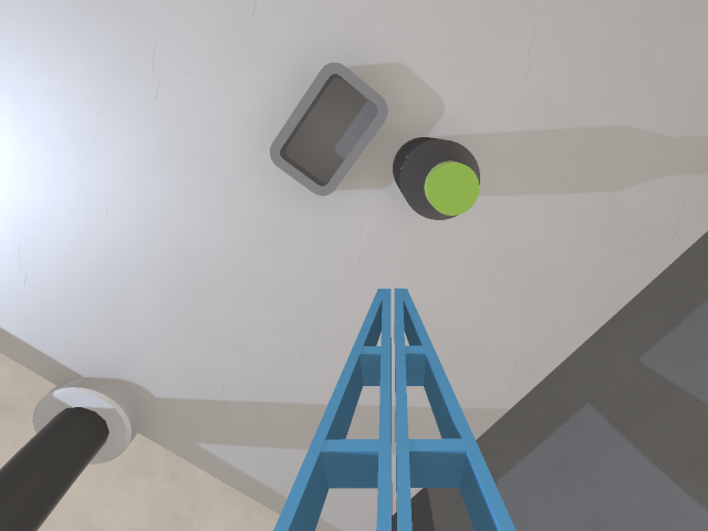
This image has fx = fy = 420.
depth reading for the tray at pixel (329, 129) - 349 mm.
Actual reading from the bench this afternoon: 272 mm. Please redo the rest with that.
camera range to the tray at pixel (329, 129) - 272 mm.
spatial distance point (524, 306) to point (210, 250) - 235 mm.
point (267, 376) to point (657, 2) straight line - 370 mm.
